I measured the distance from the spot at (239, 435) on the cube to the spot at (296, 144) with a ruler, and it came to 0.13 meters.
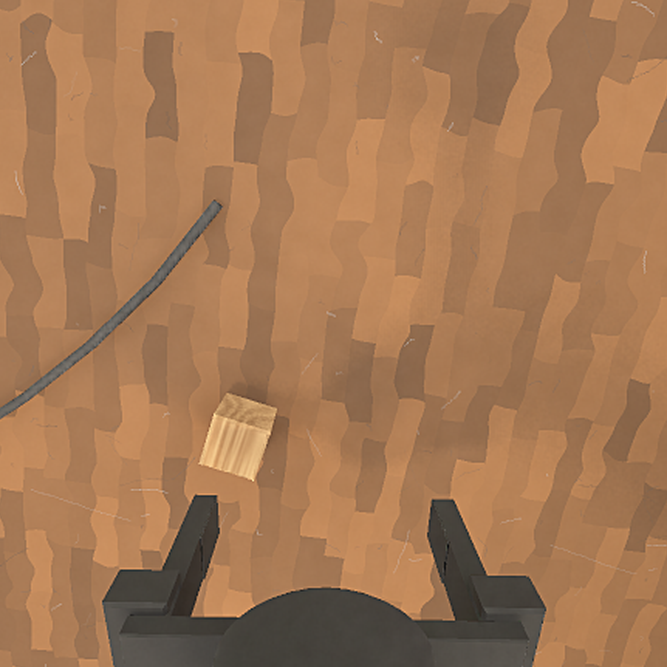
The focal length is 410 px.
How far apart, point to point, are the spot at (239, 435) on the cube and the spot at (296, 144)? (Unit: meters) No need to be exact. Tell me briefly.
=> 0.13 meters
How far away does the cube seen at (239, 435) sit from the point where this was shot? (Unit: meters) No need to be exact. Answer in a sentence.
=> The camera is 0.18 meters from the cube seen at (239, 435).
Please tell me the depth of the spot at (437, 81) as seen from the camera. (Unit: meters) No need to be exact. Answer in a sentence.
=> It's 0.17 meters away.
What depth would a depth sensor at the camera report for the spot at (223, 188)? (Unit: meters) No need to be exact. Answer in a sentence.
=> The camera is 0.18 meters from the spot at (223, 188).
